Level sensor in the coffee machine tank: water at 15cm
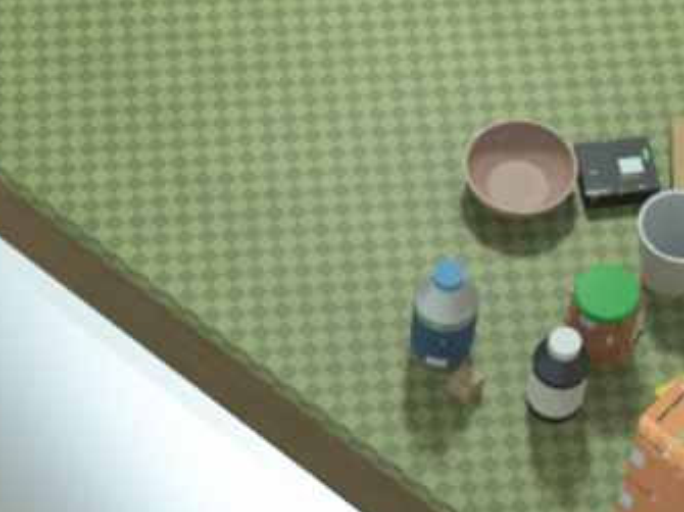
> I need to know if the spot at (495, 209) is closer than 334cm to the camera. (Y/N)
Y
